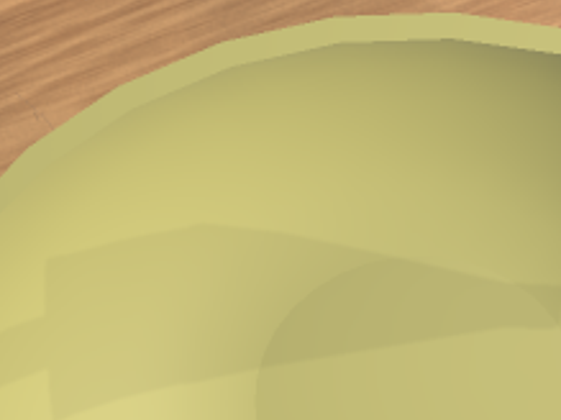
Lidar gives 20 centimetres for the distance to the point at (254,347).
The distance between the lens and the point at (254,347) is 20 centimetres.
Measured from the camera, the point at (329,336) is 20 centimetres away.
